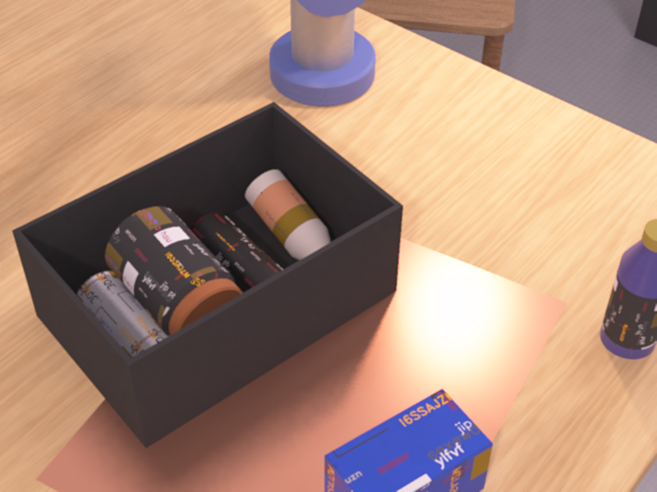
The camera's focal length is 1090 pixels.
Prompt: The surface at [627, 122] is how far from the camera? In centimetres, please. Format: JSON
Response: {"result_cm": 272.4}

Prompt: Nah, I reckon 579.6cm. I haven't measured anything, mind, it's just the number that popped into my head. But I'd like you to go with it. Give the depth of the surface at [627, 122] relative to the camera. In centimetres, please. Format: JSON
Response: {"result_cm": 272.4}

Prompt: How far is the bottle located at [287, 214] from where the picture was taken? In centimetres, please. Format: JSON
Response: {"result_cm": 109.9}

